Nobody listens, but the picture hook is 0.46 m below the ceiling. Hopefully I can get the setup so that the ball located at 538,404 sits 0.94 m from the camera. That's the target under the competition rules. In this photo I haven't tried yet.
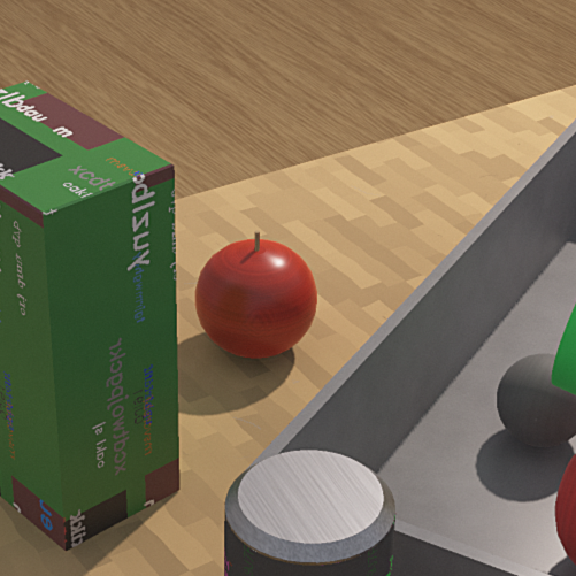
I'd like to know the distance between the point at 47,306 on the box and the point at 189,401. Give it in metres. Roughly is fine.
Around 0.17 m.

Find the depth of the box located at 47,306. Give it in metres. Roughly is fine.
The depth is 0.61 m.

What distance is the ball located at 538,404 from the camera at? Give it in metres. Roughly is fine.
The ball located at 538,404 sits about 0.71 m away.

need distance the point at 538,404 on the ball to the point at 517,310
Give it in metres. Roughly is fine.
Looks like 0.13 m.

